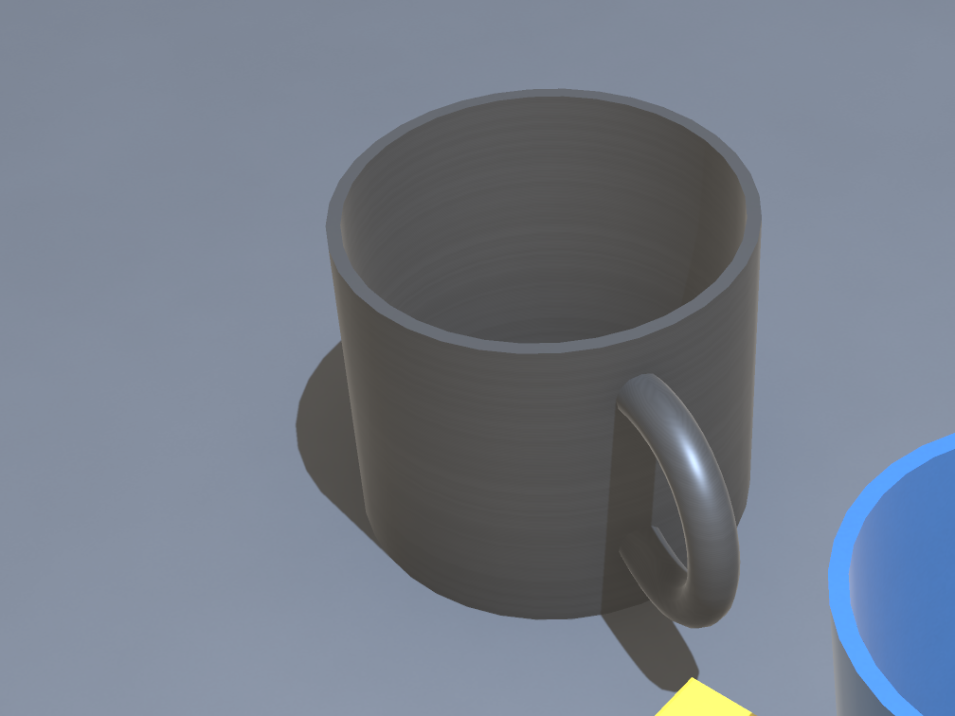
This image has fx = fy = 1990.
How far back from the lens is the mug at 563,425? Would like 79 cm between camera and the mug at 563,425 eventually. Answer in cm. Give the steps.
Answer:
Actual size ≈ 8.5 cm
Opposite edges: (342, 345), (754, 364)
Apparent size = sqrt((754 - 342)^2 + (364 - 345)^2) = 412 px
Distance = focal length * actual size / apparent size = 1990 * 8.5 / 412 = 41.1 cm
